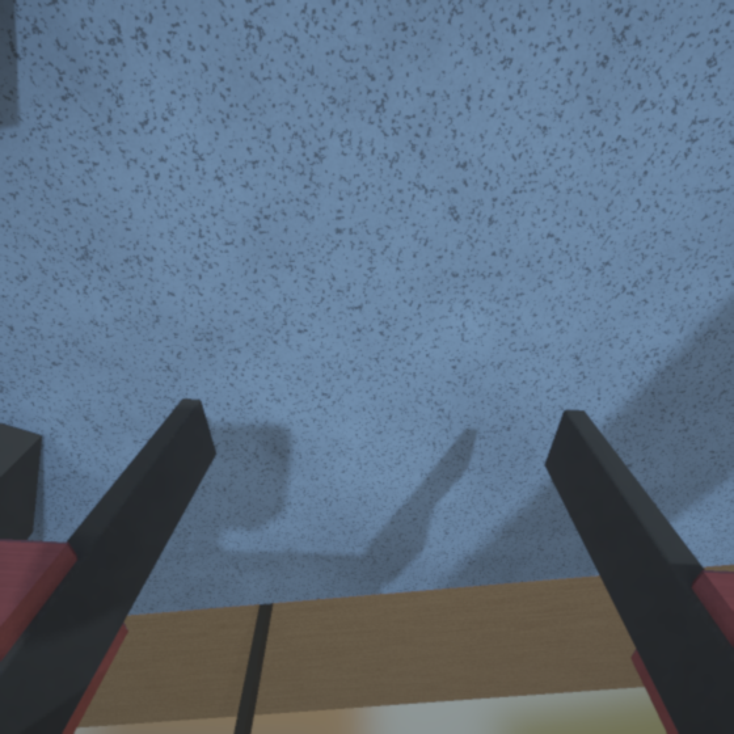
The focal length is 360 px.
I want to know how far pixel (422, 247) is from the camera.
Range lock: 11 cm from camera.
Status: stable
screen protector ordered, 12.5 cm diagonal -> 11 cm.
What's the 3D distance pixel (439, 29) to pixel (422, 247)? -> 4.9 cm.
